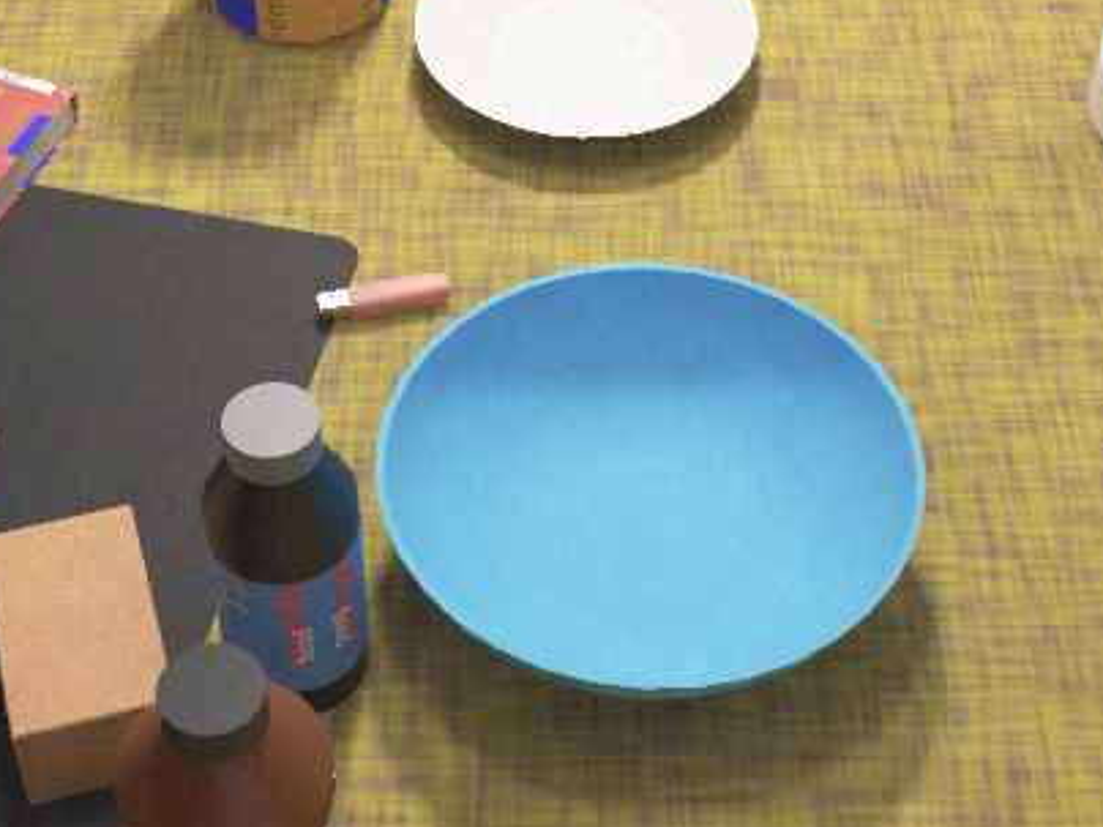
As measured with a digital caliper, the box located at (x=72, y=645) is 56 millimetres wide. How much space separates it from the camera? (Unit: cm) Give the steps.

True size ≈ 5.6 cm (your figure)
Edge pixels: (2, 672), (159, 637)
Apparent size = √((159 - 2)² + (672 - 637)²) = 161 px
Focal length ≈ 2310 px
Distance = focal length × true size / apparent size = 2310 × 5.6 / 161 = 80.3 cm
